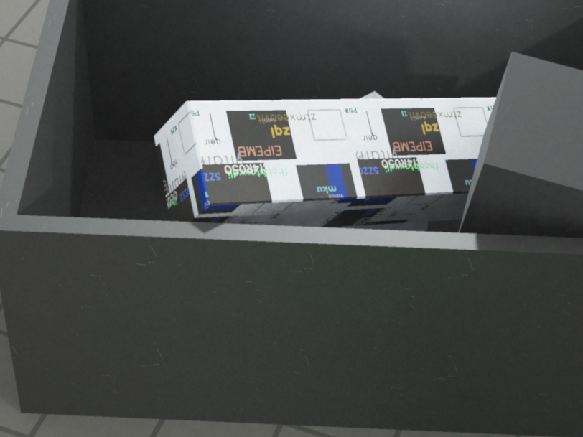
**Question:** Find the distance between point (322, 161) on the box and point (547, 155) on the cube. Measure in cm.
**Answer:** ~9.7 cm

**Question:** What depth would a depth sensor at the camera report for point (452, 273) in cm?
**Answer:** ~61.5 cm

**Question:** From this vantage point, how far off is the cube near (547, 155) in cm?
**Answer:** ~61 cm

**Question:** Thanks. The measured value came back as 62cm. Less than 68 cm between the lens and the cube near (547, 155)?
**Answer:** Yes

